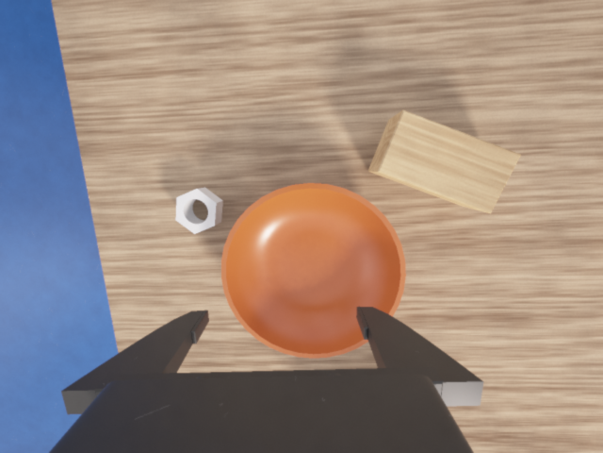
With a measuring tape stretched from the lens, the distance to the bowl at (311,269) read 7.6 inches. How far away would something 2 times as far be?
15.2 inches
